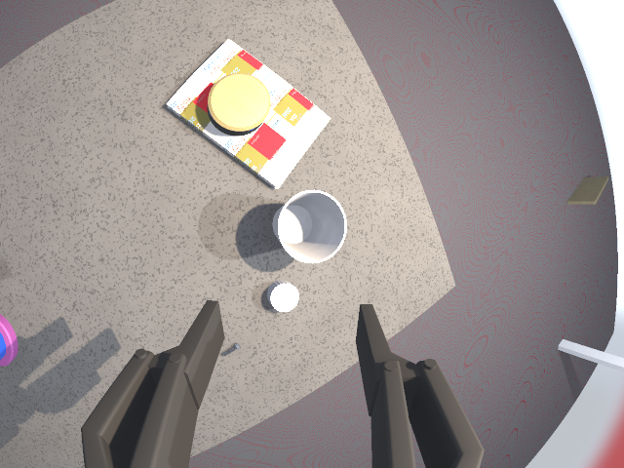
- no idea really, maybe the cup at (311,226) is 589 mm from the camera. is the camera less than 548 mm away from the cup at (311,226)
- yes
